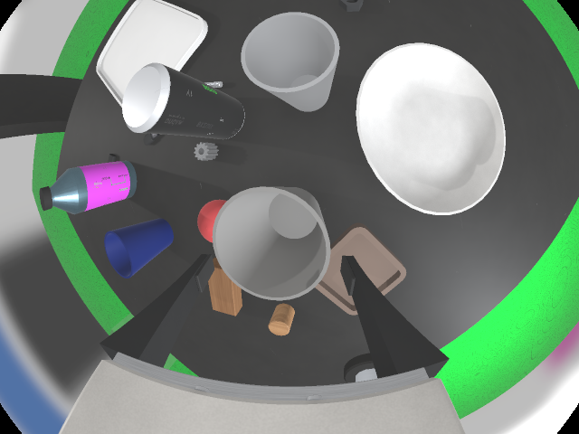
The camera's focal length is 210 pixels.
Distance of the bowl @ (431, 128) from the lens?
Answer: roughly 7.3 in
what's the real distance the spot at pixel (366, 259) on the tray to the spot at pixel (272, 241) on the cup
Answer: roughly 4.5 in
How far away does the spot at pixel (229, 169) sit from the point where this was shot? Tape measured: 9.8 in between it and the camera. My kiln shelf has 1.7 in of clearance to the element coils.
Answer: 9.8 in
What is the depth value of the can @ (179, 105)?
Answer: roughly 4.8 in
